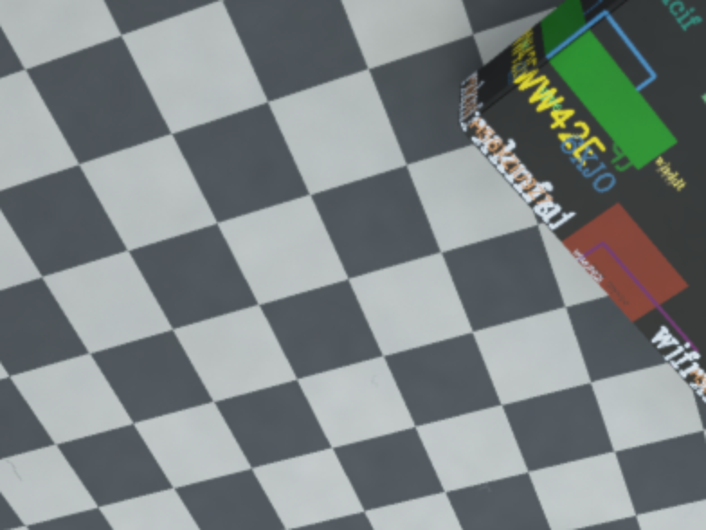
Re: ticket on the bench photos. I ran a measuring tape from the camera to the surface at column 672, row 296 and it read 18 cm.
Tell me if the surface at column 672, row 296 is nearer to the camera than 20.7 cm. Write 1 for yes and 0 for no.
1

